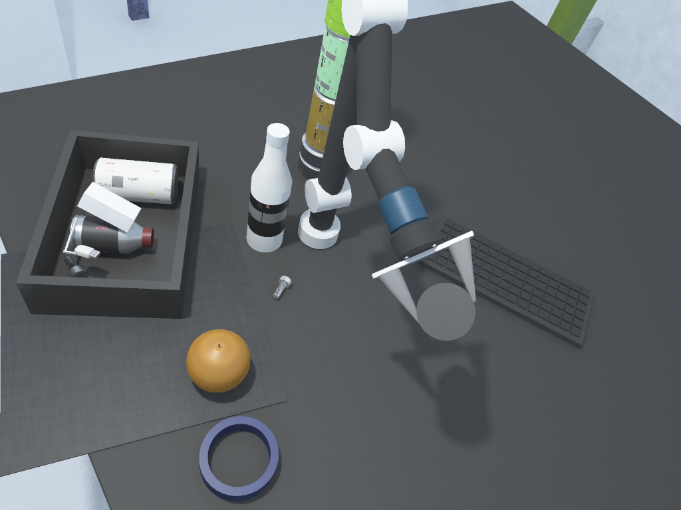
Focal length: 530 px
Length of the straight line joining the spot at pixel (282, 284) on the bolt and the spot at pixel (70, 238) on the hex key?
30.9 cm
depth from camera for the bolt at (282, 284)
83 cm
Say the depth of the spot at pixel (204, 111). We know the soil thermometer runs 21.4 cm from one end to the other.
106.7 cm
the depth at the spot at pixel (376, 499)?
67.5 cm
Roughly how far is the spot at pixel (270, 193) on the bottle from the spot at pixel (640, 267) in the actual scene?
73.8 cm
